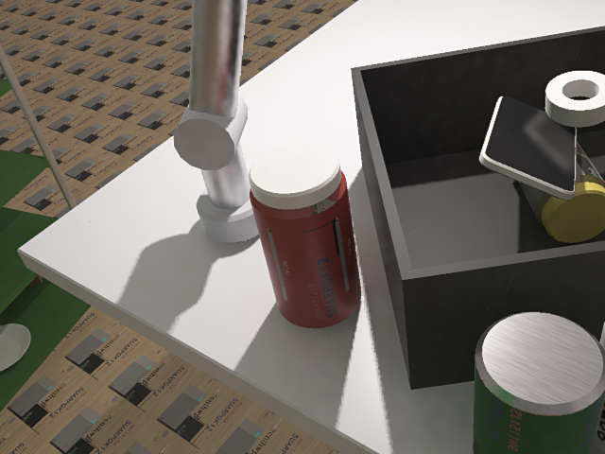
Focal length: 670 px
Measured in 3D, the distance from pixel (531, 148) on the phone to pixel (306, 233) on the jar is 20.4cm.
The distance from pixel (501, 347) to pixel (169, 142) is 55.9cm.
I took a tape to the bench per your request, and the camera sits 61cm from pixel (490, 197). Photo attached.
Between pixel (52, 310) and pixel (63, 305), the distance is 2.6cm.
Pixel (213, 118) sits 53.9cm from the camera.
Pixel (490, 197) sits 61cm from the camera.
